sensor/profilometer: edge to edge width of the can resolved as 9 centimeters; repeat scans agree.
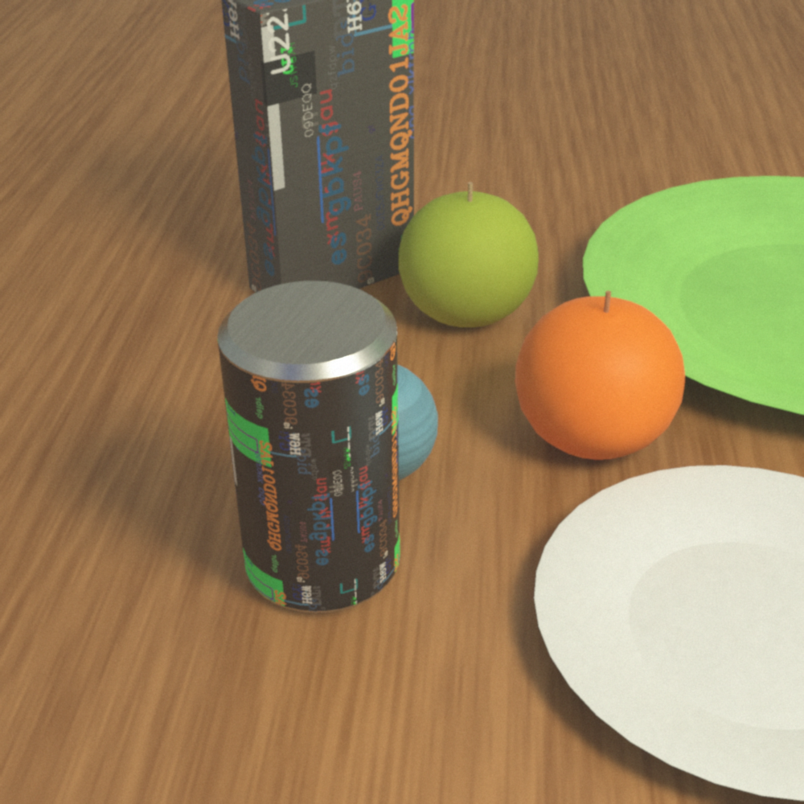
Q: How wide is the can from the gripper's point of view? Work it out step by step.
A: Actual span ~ 9.0 cm (as stated)
There's nothing to calculate: the width is 9.0 cm.
